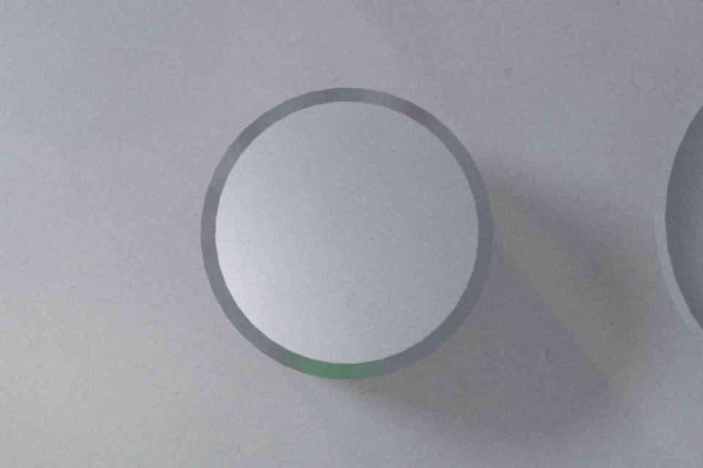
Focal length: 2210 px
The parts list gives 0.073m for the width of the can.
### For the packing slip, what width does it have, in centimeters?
7.3cm

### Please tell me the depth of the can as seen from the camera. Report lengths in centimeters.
About 55.2cm

